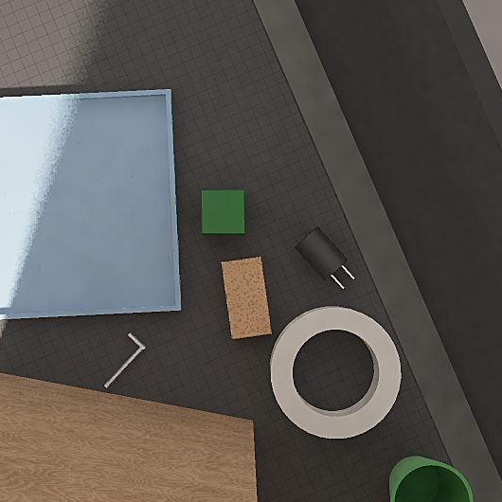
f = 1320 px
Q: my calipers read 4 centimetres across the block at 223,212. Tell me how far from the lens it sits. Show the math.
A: True size = 4.0 cm (from the question)
Edge pixels: (201, 212), (244, 212)
Size in the image = 244 - 201 = 43 px
Distance from the camera = focal length · true size / size in the image = 1320 · 4.0 / 43 = 122.8 cm
